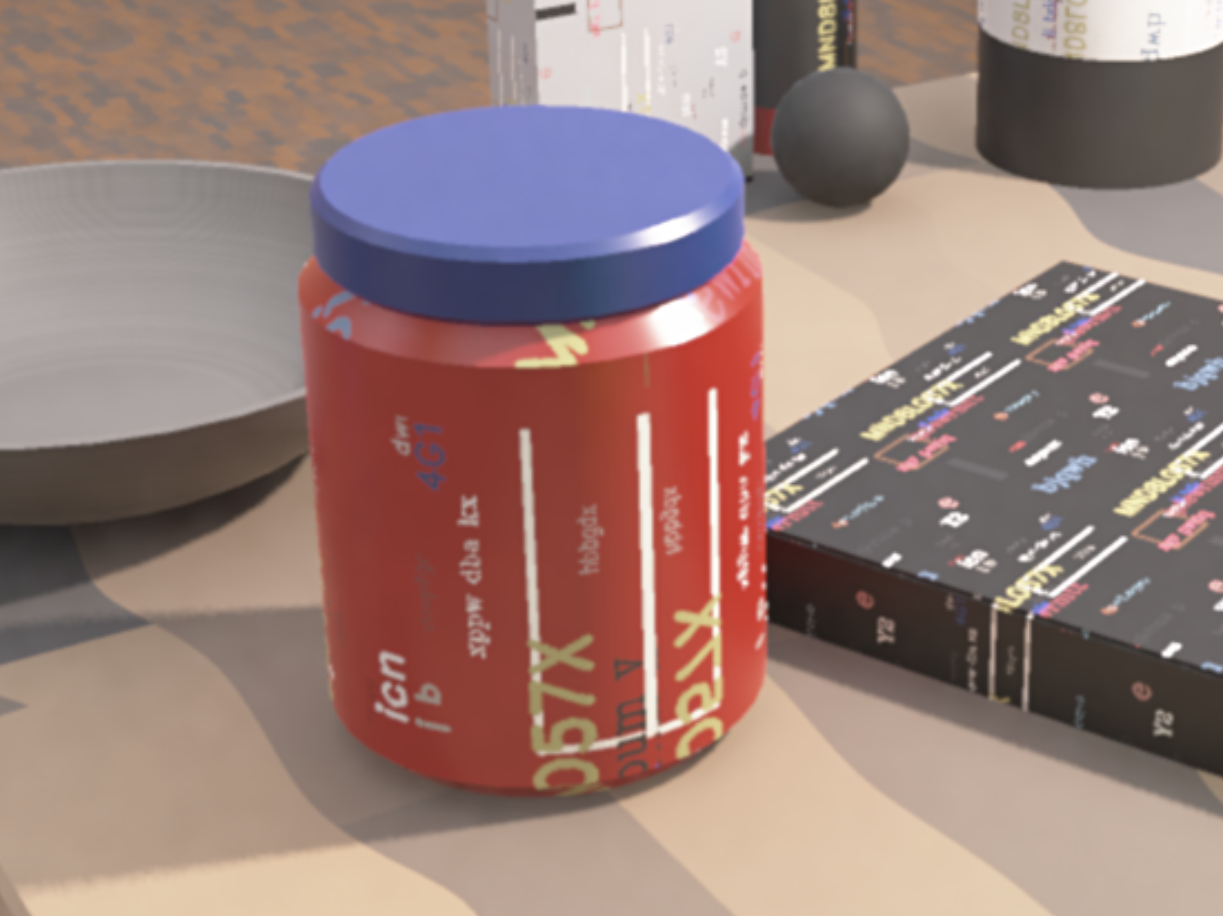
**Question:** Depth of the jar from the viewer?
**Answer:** 485 mm

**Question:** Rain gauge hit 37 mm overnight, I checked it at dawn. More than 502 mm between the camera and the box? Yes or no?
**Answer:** Yes

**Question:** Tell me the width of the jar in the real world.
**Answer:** 81 mm

